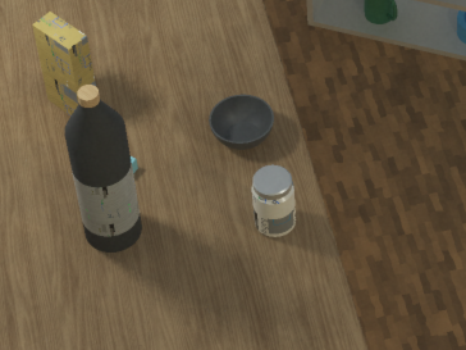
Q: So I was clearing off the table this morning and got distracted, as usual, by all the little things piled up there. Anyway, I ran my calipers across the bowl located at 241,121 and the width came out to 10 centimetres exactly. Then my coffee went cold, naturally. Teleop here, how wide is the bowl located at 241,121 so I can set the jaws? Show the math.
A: Physical size = 10.0 cm (given)
There's nothing to calculate: the width is 10.0 cm.
